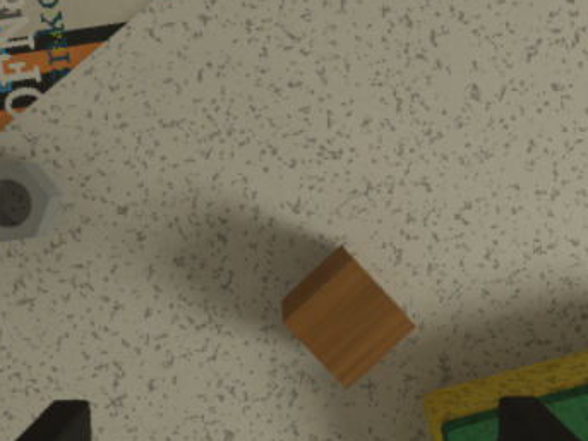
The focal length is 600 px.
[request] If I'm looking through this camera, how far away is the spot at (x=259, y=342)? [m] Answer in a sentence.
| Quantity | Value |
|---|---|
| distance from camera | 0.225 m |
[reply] It's 0.225 m away.
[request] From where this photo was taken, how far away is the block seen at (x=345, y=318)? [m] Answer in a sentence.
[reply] The depth is 0.194 m.
